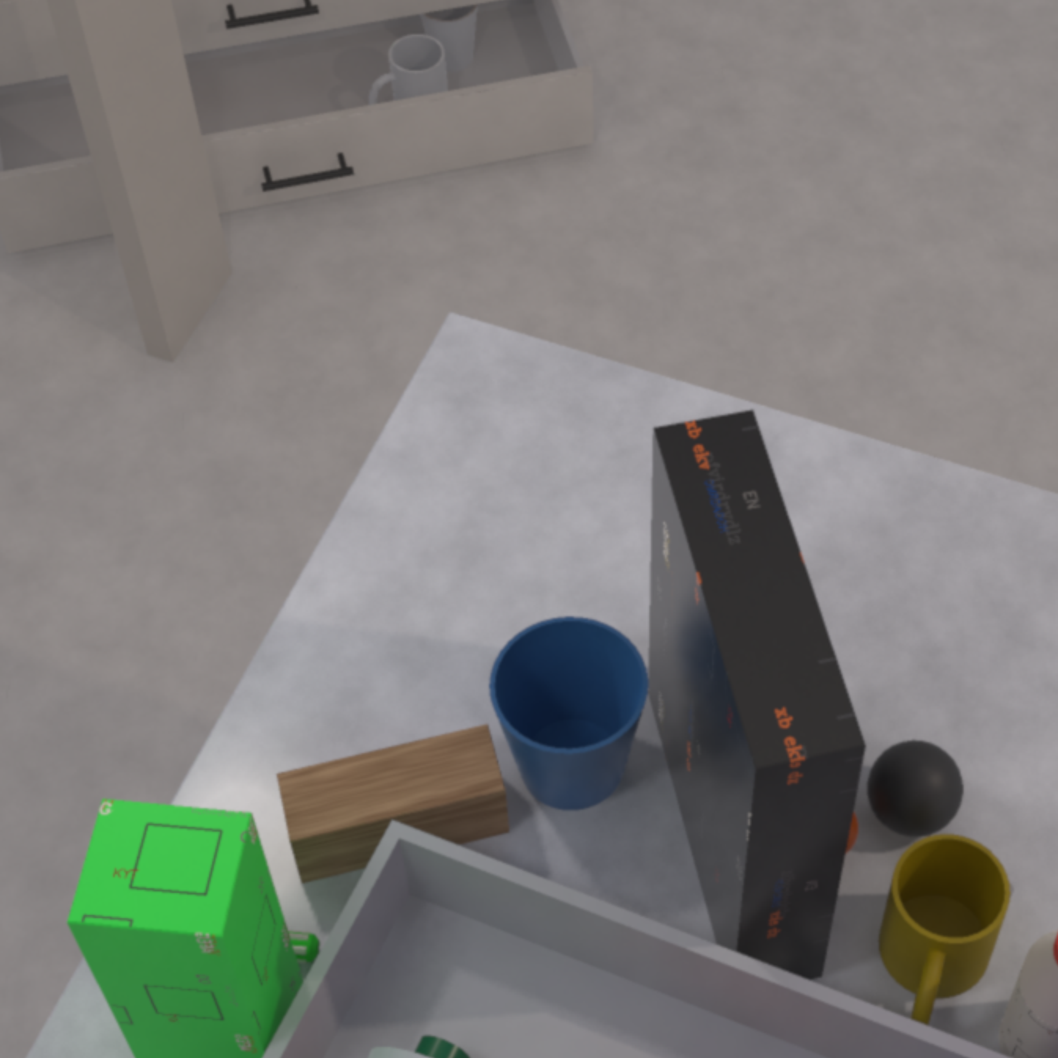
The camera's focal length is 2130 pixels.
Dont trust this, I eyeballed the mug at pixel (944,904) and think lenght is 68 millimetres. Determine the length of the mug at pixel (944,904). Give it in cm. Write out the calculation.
Depth: about 118.8 cm
Endpoints: (915, 996), (967, 838)
Size in pixels = sqrt((967 - 915)^2 + (996 - 838)^2) = 166 px
Physical size = depth * size in pixels / focal length = 118.8 * 166 / 2130 = 9.3 cm
